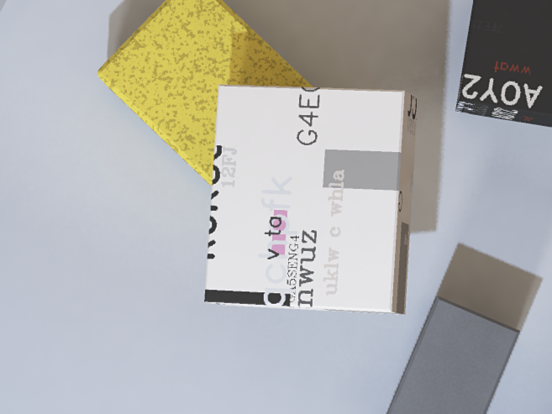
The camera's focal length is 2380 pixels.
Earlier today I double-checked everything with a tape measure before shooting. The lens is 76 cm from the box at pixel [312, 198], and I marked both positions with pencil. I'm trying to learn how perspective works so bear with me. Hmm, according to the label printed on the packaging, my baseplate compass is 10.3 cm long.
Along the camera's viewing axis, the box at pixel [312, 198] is 76 cm out.
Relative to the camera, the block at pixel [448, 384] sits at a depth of 78.4 cm.
